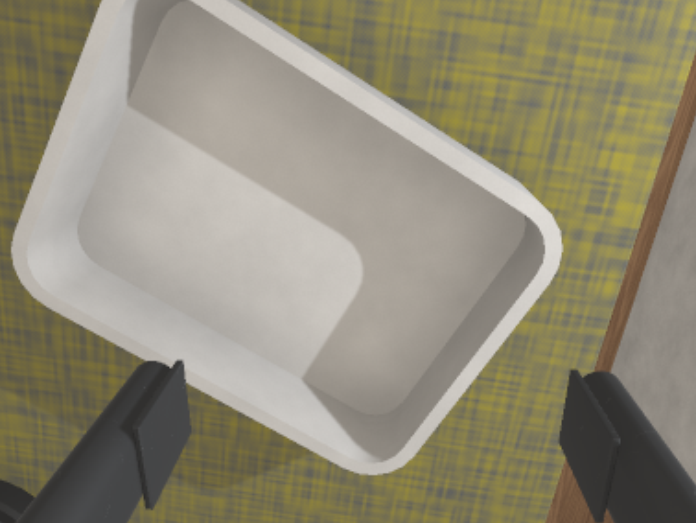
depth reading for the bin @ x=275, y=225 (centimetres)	33.4
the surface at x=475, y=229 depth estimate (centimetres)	32.4
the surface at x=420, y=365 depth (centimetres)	35.1
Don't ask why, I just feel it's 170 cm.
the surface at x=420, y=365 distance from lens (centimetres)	35.1
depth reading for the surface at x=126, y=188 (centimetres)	33.5
